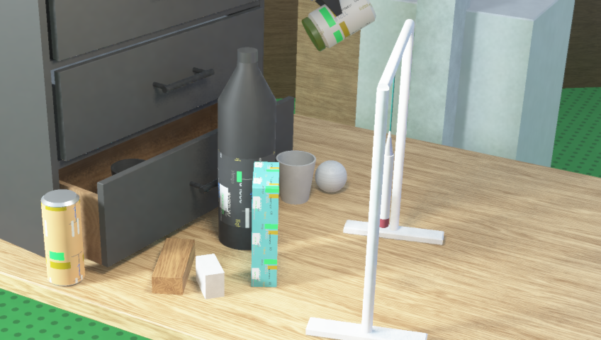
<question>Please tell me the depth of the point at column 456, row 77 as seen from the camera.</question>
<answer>The camera sees the point at column 456, row 77 at a depth of 2.77 metres.</answer>
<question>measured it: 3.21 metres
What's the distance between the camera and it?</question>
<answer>The distance from the camera to the point at column 456, row 77 is 3.21 metres.</answer>
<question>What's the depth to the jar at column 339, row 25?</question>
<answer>The z-distance from the camera to the jar at column 339, row 25 is 2.19 metres.</answer>
